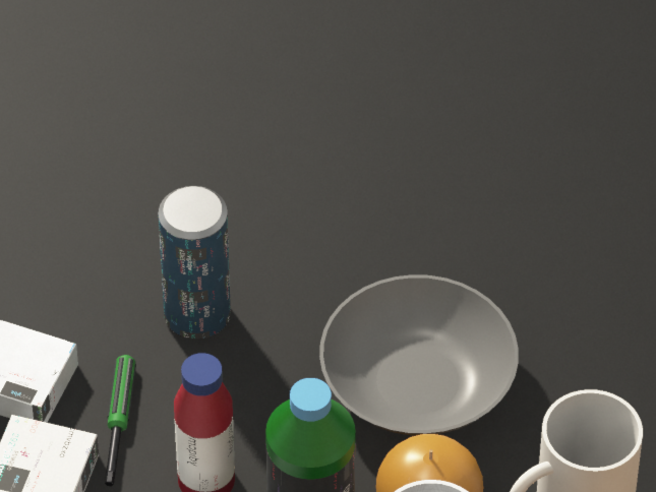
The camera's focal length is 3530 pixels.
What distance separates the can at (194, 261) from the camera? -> 2.72 meters.
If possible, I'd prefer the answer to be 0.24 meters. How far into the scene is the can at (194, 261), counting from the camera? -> 2.72 meters.
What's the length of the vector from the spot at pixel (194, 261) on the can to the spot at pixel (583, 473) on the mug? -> 0.35 meters.
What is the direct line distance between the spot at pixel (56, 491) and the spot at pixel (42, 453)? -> 0.04 meters.
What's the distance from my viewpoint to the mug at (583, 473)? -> 2.59 meters.
